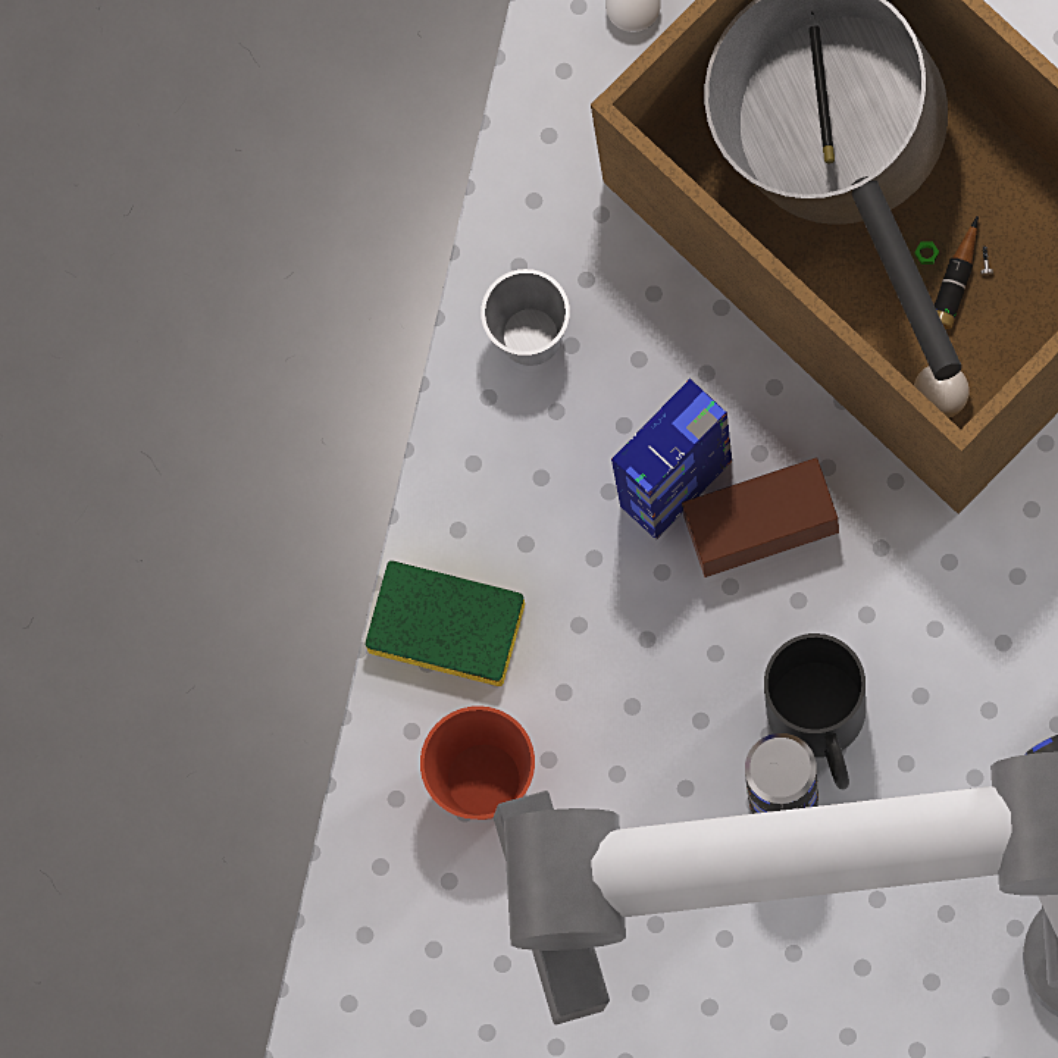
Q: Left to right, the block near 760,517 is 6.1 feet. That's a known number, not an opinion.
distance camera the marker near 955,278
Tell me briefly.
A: 16.5 feet or so.
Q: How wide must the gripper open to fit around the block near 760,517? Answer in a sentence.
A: It looks closer to 0.2 feet, so I'd double-check that 6.1 feet.
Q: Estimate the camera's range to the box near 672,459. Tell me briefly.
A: 15.9 feet, roughly.
